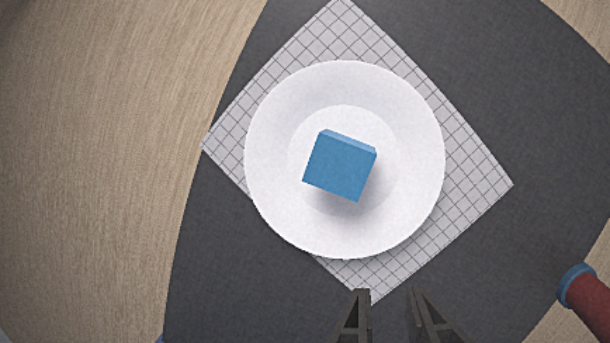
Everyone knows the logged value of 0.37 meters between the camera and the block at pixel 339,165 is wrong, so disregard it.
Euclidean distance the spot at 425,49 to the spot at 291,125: 0.199 meters
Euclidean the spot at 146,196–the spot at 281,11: 1.17 meters
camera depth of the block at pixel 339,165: 0.319 meters
